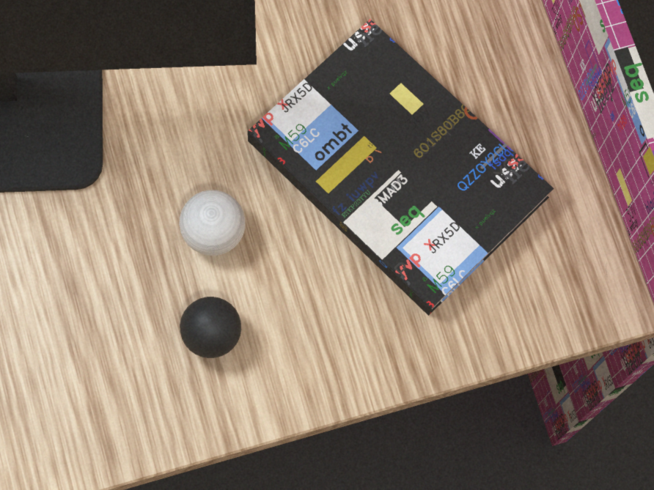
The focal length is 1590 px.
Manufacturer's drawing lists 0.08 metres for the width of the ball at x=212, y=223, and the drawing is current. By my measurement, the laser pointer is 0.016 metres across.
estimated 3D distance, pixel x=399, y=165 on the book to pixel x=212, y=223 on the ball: 0.25 metres
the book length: 0.33 metres
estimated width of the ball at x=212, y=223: 0.08 metres
